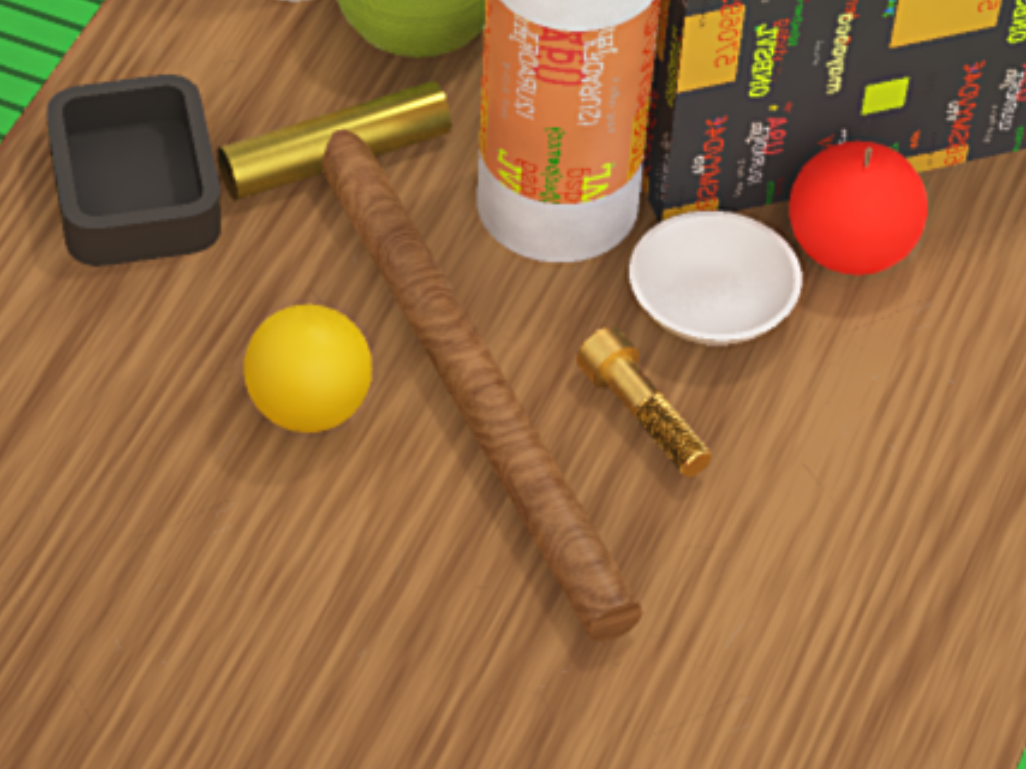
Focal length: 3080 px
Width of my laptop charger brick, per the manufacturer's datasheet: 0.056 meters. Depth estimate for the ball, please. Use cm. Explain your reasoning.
True size ≈ 5.4 cm
Edges: (246, 368), (371, 368)
Apparent size = 371 - 246 = 125 px
Distance = focal length * true size / apparent size = 3080 * 5.4 / 125 = 133.1 cm
